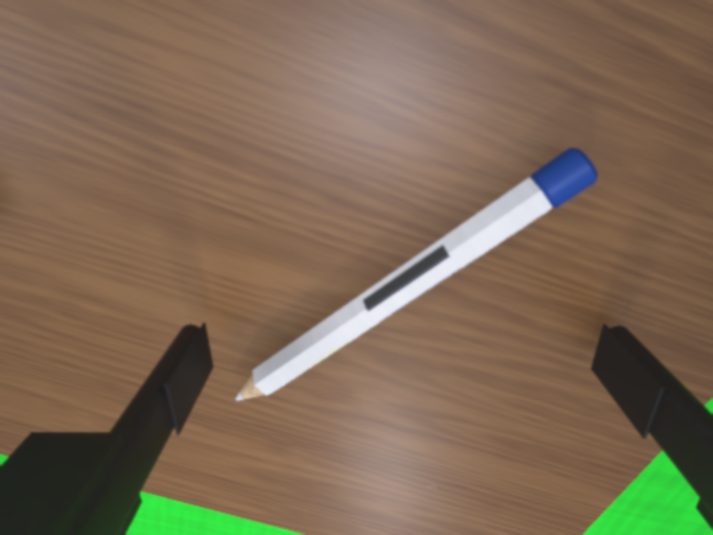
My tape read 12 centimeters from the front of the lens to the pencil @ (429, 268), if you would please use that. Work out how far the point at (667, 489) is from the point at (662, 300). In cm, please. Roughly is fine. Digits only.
9
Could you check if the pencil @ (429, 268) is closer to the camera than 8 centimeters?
no
